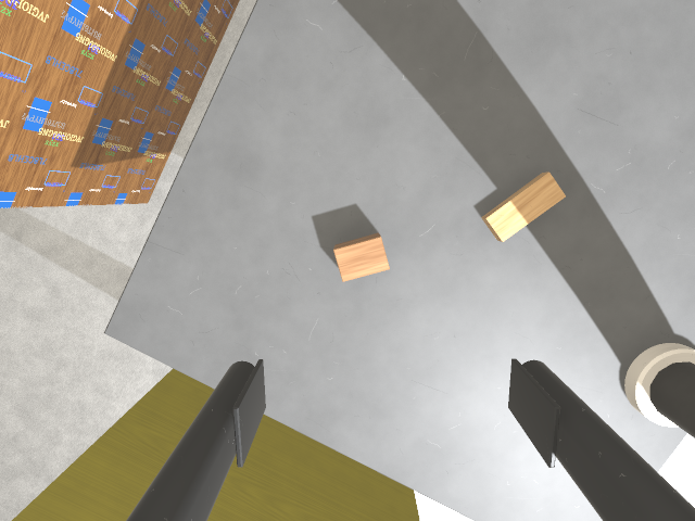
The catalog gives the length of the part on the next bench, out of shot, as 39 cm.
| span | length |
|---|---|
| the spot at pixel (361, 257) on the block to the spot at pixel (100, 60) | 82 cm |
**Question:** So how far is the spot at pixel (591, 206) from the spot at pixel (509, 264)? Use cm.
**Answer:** 14

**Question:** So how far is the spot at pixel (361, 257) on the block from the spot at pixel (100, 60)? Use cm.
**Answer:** 82

